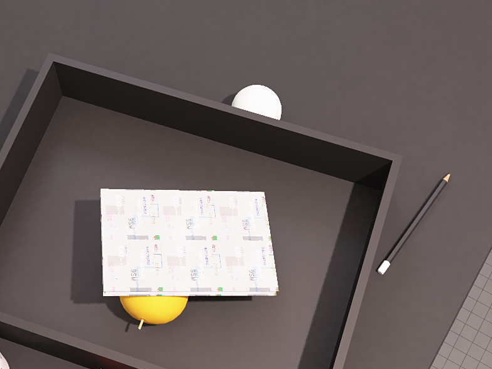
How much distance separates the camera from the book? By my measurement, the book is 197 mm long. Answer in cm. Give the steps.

Physical span = 19.7 cm (your figure)
Edge pixels: (102, 242), (271, 242)
Span in pixels = 271 - 102 = 169 px
Focal length ≈ 900 px
Depth = focal length * physical span / span in pixels = 900 * 19.7 / 169 = 104.9 cm
